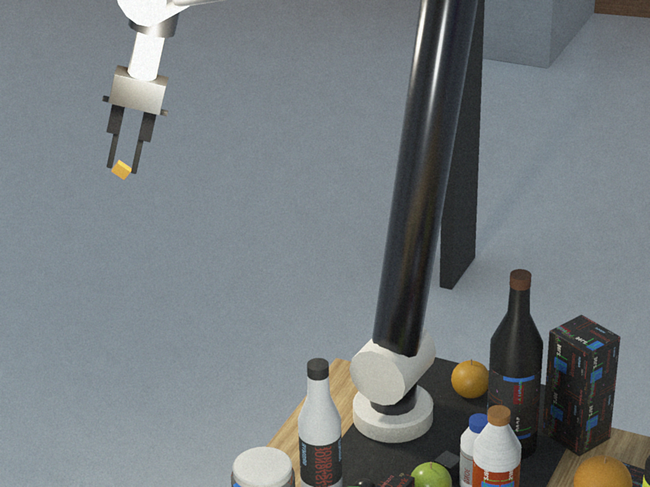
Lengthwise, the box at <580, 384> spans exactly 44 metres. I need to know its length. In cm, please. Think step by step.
44 metres can't be right, so I'll go by the picture.
Depth ≈ 205.6 cm
Endpoints: (573, 452), (586, 318)
Size in pixels = √((586 - 573)² + (452 - 318)²) = 135 px
Focal length ≈ 1390 px
Actual size = depth × size in pixels / focal length = 205.6 × 135 / 1390 = 20.0 cm
